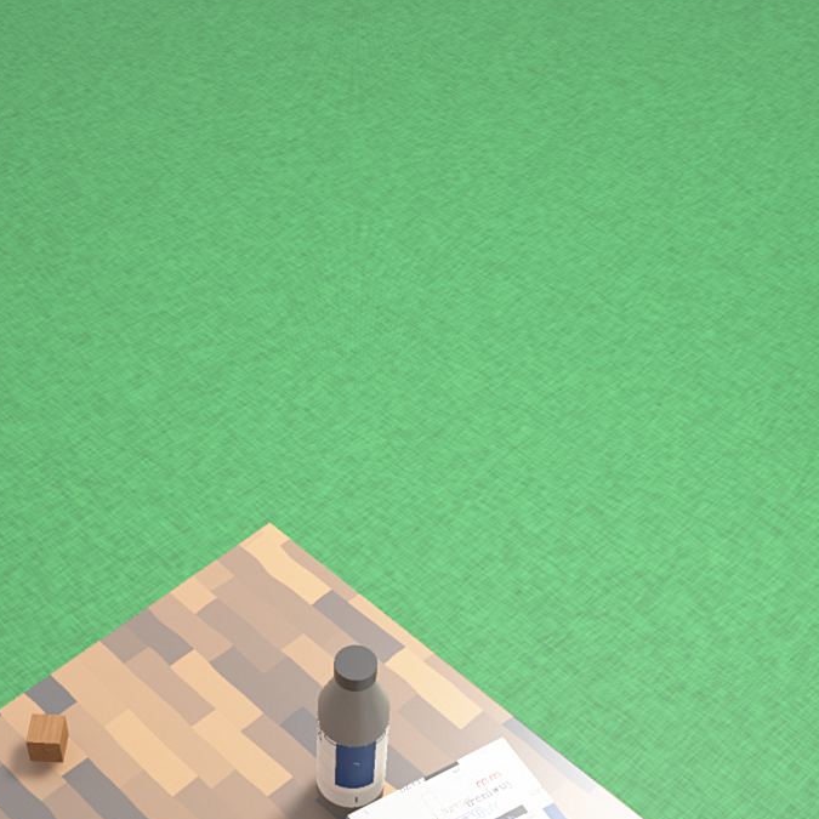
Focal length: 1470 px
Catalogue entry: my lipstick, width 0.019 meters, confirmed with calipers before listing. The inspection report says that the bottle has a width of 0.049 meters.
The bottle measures 0.049 meters across.
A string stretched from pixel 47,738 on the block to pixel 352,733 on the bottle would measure 0.248 meters.
